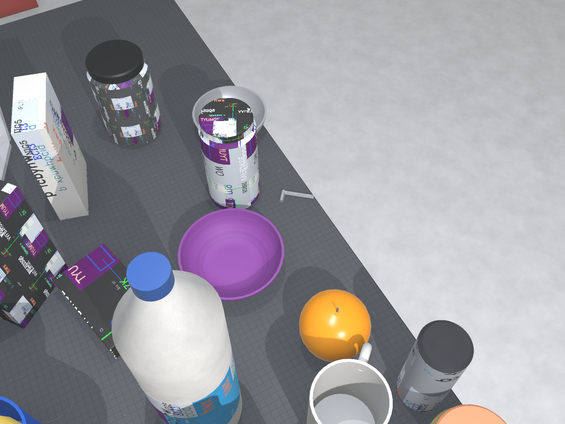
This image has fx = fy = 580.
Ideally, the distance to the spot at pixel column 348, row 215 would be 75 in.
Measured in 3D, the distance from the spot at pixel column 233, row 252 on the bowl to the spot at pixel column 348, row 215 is 38.2 in.
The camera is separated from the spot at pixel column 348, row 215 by 66.5 in.
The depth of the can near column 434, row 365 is 21.1 in.
